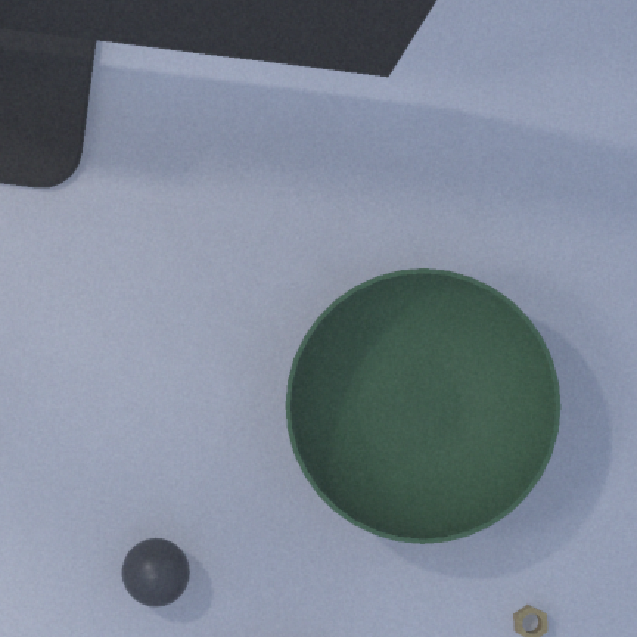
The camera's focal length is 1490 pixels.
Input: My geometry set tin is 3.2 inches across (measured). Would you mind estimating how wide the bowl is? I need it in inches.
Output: 6.5 inches
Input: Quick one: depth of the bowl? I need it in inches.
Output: 37.3 inches
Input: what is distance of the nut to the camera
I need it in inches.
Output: 37.2 inches
